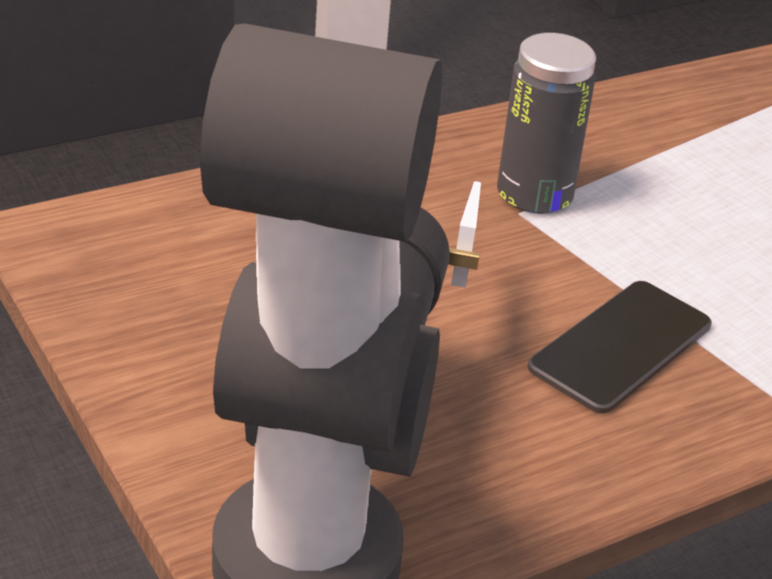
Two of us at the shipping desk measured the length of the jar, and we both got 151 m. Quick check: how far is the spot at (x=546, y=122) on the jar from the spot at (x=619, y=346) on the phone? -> About 203 mm
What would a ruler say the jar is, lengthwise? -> It looks closer to 151 mm, so I'd double-check that 151 m.
